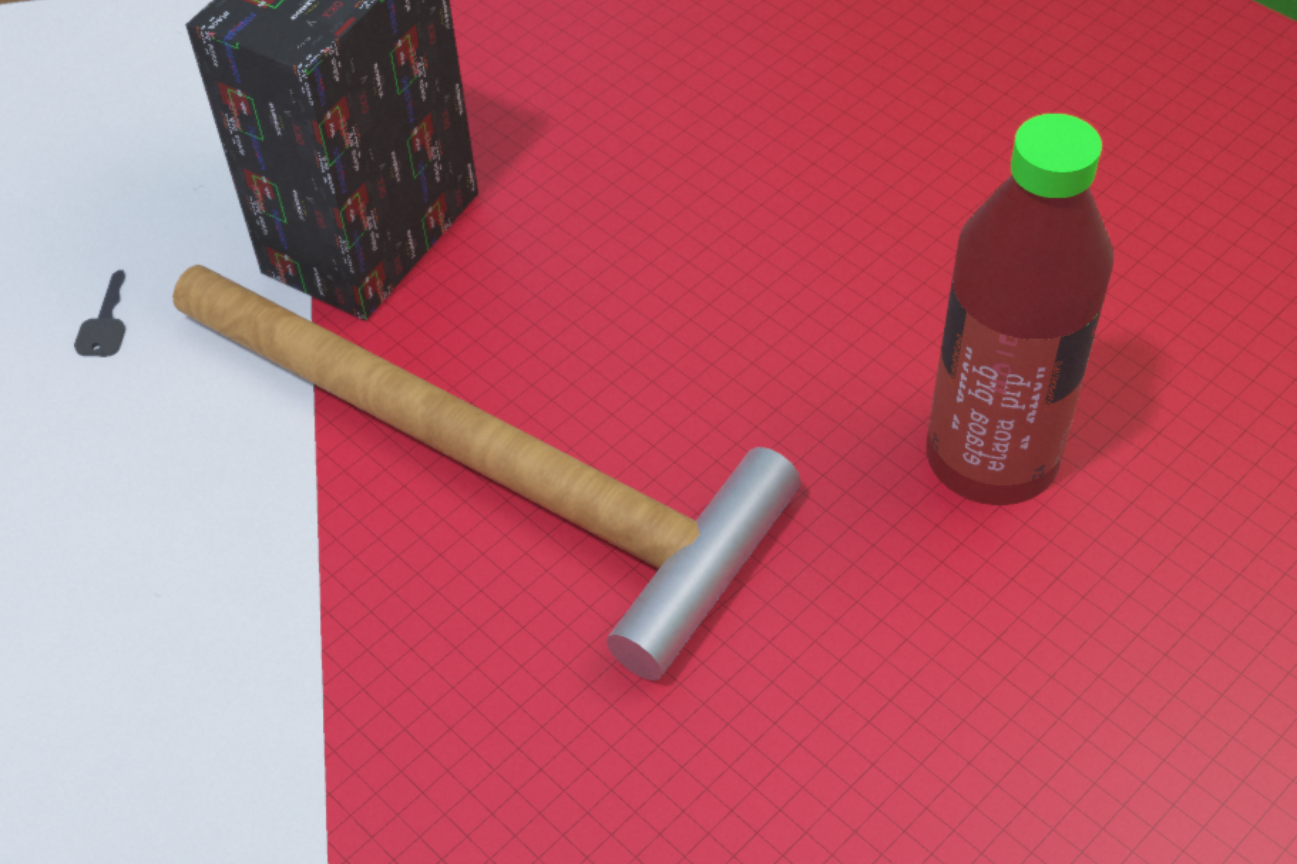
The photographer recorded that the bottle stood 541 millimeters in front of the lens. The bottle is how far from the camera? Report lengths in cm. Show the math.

Depth = 54.1 cm (from the question)
Answer: 54.1 cm
